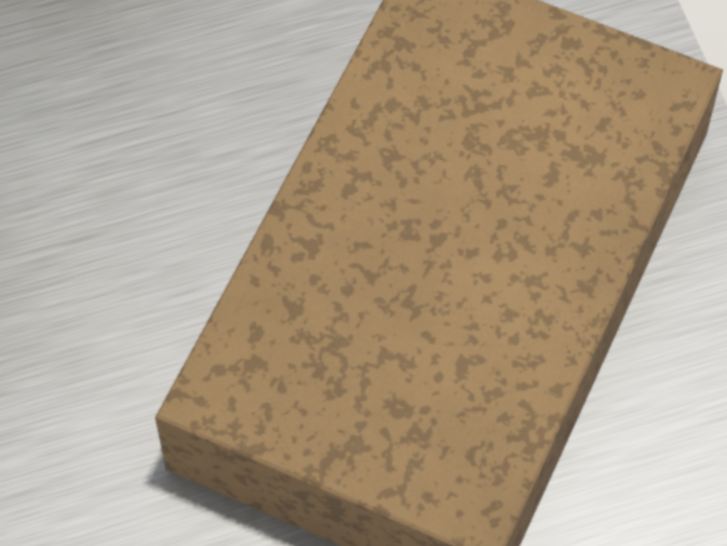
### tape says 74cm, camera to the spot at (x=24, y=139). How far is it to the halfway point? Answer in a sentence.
That would be 37cm.

